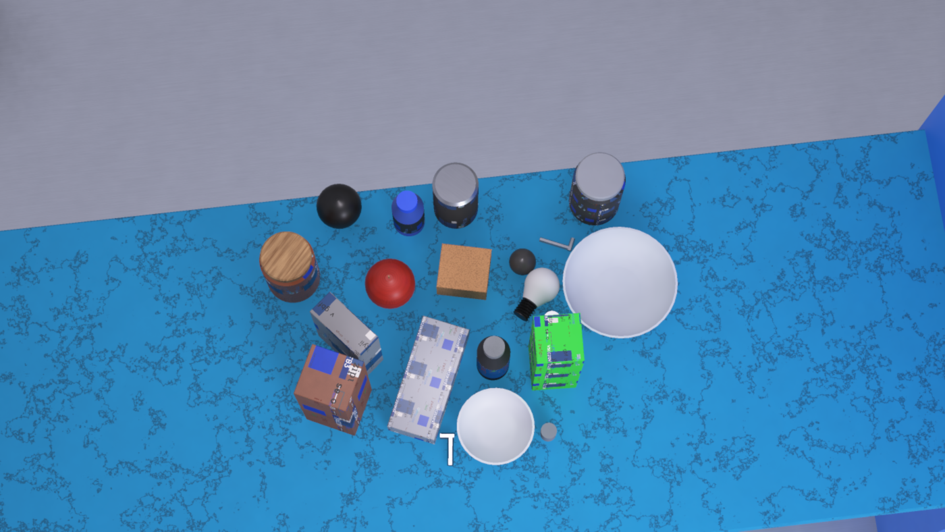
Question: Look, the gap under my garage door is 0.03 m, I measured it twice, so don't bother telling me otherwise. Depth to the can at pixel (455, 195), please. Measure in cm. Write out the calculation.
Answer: True span ≈ 6.4 cm
Edges: (433, 195), (478, 195)
Span in the image = 478 - 433 = 45 px
Focal length ≈ 1740 px
Distance = focal length · true span / span in the image = 1740 · 6.4 / 45 = 247.5 cm
